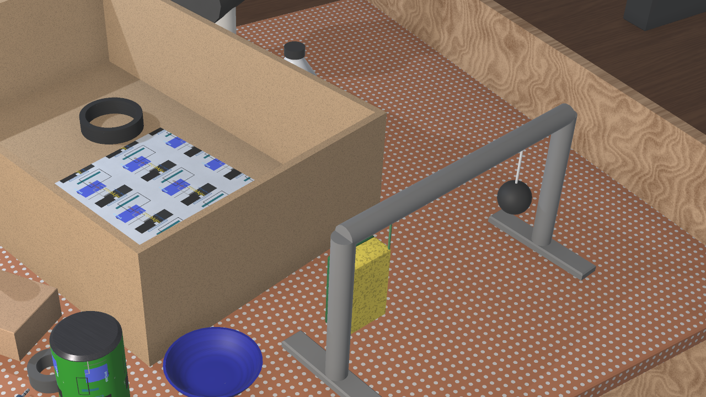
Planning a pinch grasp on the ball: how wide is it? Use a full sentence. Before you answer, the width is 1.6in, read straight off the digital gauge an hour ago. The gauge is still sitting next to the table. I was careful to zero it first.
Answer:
Edge to edge, the ball spans 1.6in.
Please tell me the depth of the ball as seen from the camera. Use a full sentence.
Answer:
The ball sits 48.8in from the camera.
